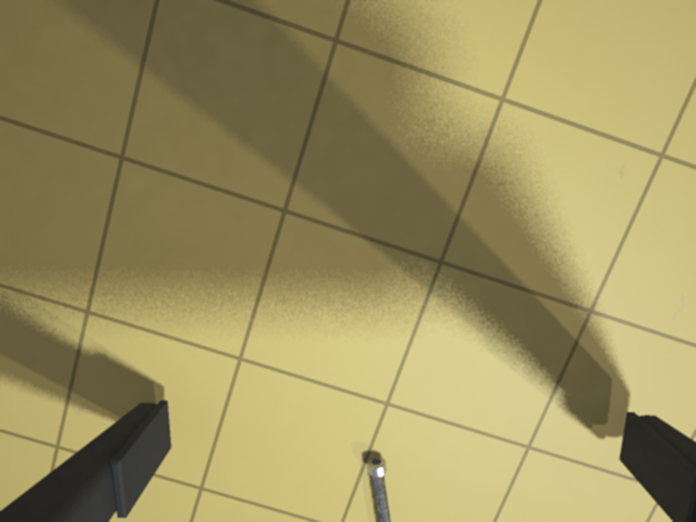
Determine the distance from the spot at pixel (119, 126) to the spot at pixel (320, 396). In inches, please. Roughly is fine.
3
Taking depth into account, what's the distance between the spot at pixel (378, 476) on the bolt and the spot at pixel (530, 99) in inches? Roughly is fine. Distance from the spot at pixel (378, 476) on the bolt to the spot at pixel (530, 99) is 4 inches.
4
